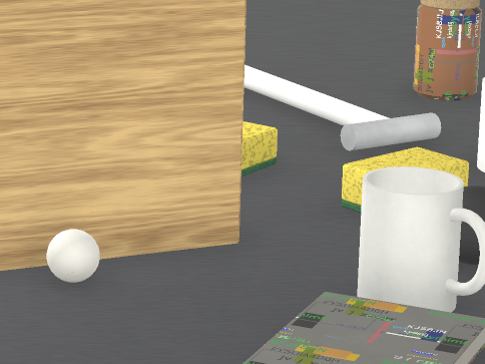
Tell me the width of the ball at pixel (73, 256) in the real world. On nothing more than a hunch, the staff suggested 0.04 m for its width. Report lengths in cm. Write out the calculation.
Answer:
Distance from the camera ≈ 151.6 cm
Edges: (54, 274), (92, 236)
Apparent span = √((92 - 54)² + (274 - 236)²) = 54 px
Focal length ≈ 1900 px
Real span = distance from the camera × apparent span / focal length = 151.6 × 54 / 1900 = 4.3 cm
